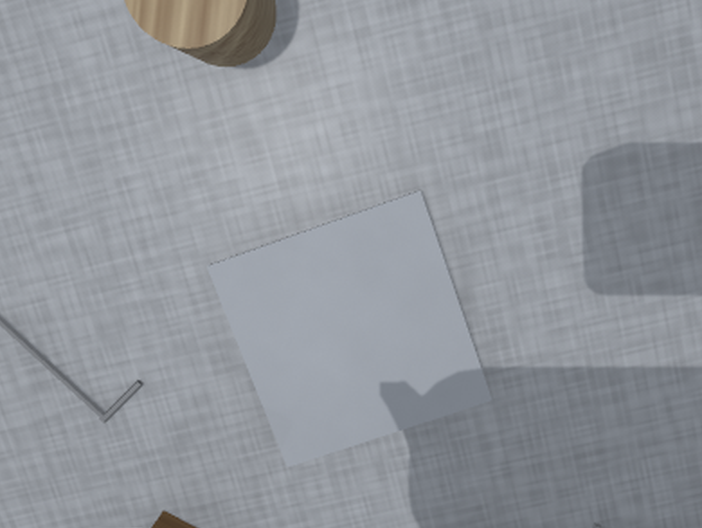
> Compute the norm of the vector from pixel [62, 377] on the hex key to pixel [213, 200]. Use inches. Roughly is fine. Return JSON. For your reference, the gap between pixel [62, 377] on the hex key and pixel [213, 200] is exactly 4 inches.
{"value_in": 4}
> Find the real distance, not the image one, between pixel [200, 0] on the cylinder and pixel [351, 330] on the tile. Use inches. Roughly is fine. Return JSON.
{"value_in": 5}
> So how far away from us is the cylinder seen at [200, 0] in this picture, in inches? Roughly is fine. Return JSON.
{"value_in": 10}
